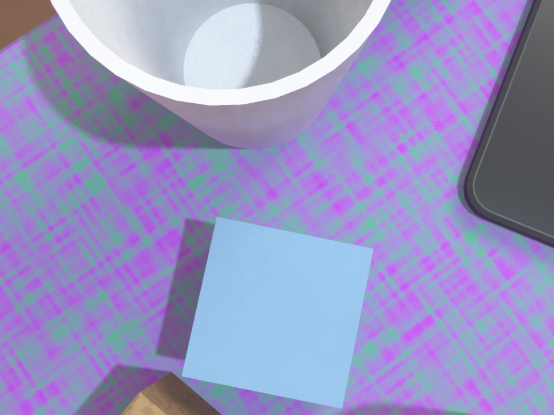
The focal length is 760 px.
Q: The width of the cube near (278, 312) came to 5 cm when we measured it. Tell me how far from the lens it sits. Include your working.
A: True size ≈ 5.0 cm (from the question)
Edge pixels: (199, 296), (357, 328)
Size in the image = √((357 − 199)² + (328 − 296)²) = 161 px
Depth = focal length × true size / size in the image = 760 × 5.0 / 161 = 23.6 cm
